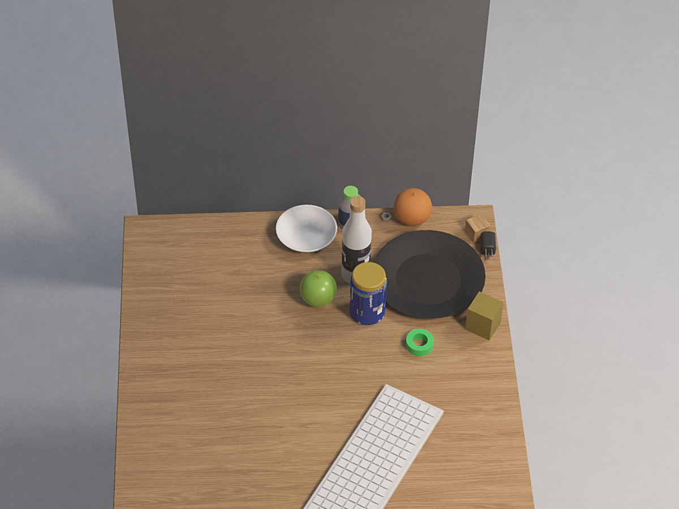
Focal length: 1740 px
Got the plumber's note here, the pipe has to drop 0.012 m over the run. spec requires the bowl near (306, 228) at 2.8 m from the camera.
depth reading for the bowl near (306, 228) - 3.7 m
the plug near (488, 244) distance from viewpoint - 3.7 m
